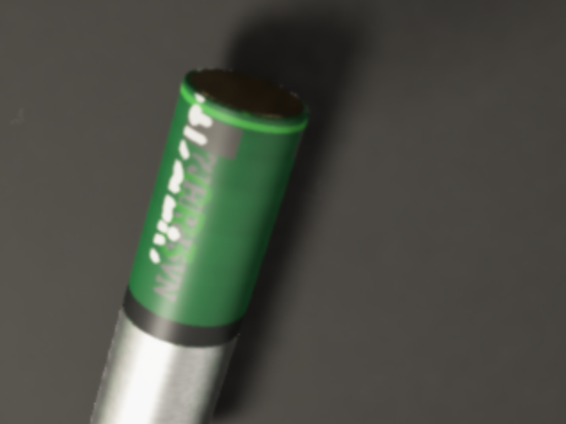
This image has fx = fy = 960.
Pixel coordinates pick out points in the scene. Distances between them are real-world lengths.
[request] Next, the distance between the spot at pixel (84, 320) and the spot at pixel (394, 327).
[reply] roughly 52 mm
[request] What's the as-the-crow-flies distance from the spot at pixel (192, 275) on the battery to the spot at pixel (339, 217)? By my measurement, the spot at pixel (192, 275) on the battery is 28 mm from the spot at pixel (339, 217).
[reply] According to the information above, 28 mm.
